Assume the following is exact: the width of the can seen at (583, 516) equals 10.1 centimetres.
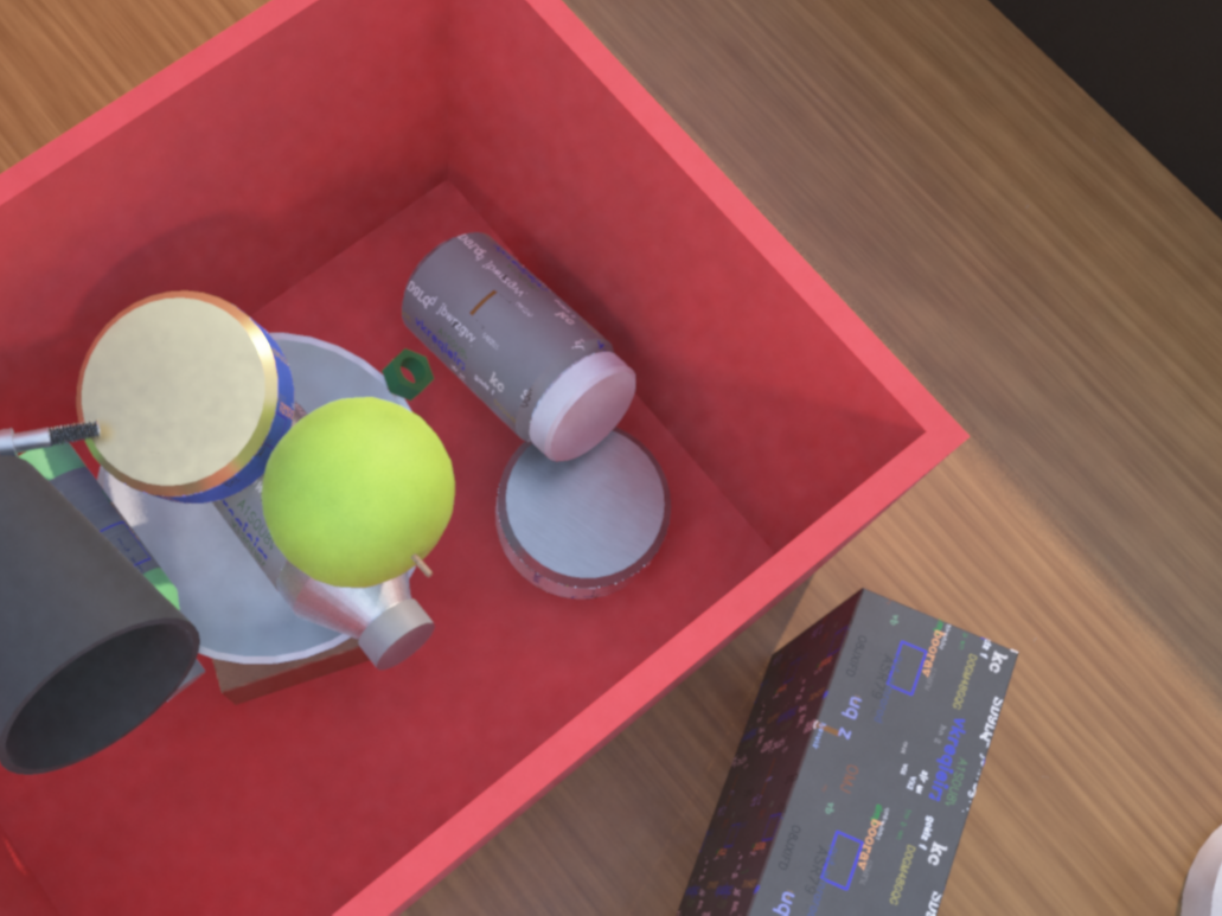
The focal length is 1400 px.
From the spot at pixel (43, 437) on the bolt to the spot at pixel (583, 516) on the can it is 30.5 centimetres.
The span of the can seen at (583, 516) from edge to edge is 10.1 centimetres.
